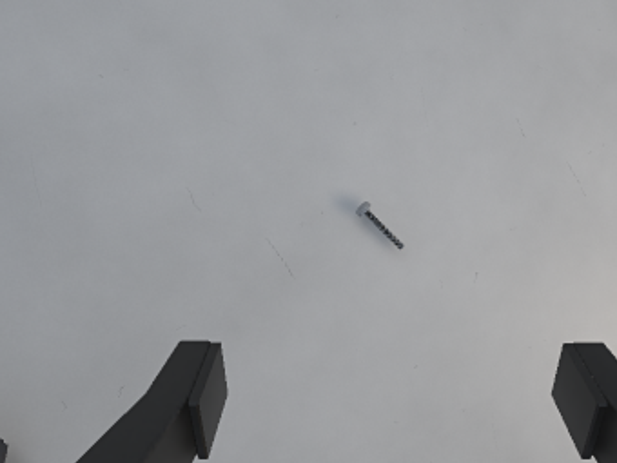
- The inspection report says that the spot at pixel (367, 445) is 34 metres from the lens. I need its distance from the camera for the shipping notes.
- I think there's been a mix-up: it looks like 0.225 metres, not 34 metres.
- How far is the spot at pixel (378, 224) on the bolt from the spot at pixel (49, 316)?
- approx. 0.131 metres
